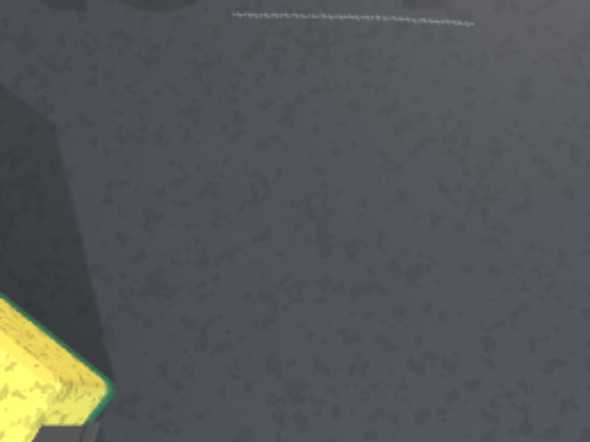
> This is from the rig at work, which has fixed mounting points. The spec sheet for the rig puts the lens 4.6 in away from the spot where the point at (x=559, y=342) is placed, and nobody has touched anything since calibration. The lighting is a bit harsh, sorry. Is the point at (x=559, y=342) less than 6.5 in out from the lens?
Yes
